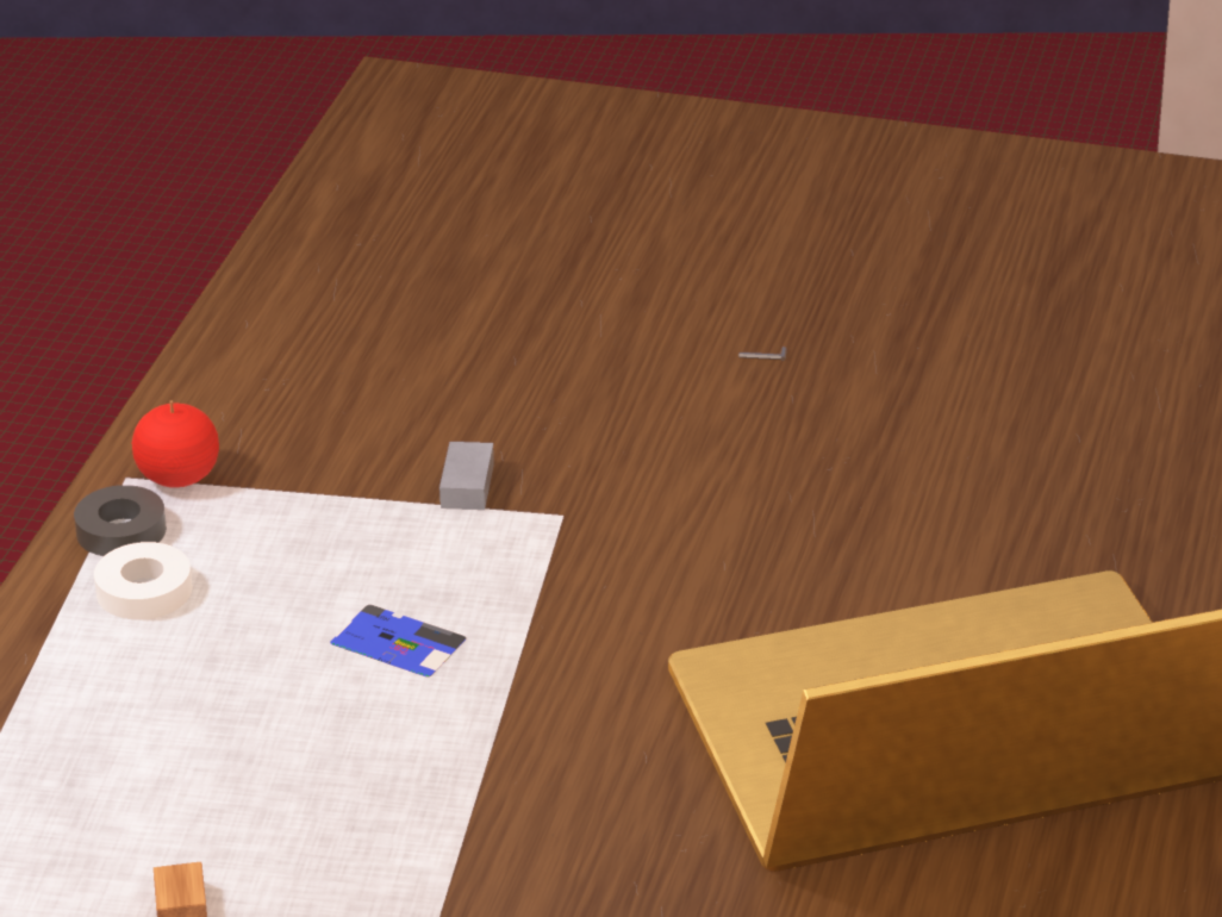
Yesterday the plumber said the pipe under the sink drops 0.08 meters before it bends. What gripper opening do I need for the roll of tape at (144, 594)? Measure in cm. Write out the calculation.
Depth: about 263.7 cm
Edges: (94, 580), (191, 580)
Span in pixels = 191 - 94 = 97 px
Focal length: about 3580 px
Real span = depth * span in pixels / focal length = 263.7 * 97 / 3580 = 7.1 cm
